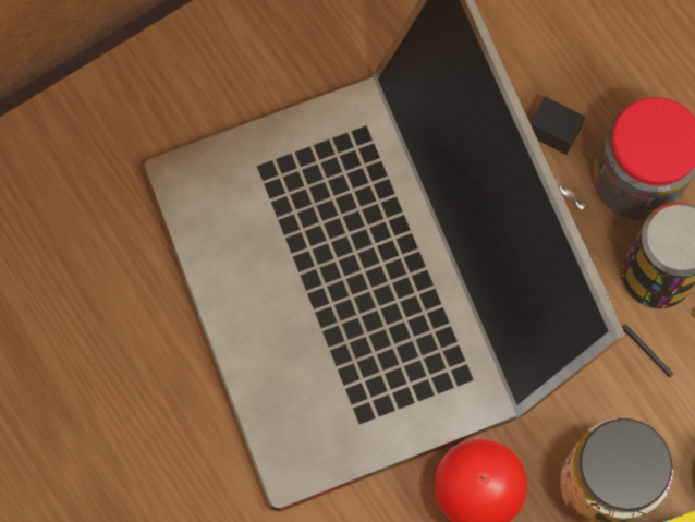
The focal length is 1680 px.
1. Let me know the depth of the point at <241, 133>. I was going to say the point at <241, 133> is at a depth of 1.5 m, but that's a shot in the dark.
1.58 m
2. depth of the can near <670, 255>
1.43 m
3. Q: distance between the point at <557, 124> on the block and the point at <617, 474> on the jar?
0.35 m
